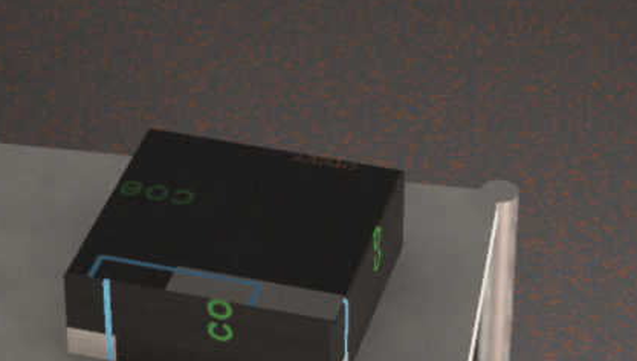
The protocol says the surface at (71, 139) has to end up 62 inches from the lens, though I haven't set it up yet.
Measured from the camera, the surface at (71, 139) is 77 inches away.
